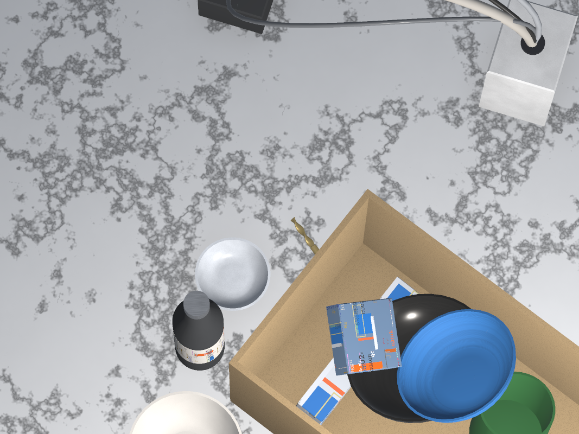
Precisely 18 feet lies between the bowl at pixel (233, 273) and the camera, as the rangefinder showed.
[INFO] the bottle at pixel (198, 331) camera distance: 17.2 feet
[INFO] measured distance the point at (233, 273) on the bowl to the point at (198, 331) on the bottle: 0.9 feet
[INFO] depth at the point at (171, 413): 17.7 feet
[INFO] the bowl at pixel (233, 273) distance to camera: 18 feet
